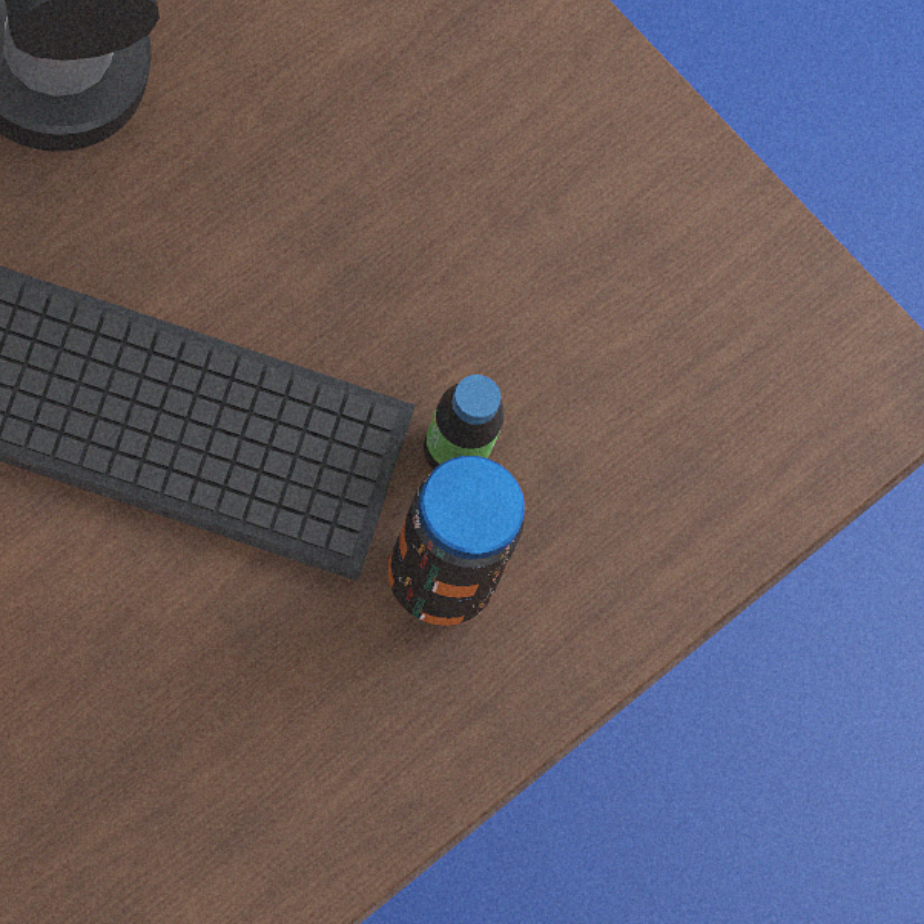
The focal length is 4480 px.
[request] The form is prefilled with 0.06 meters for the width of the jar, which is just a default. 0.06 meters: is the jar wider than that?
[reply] Yes
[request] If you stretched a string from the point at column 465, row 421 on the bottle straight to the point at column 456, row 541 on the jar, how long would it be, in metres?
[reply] Roughly 0.12 meters
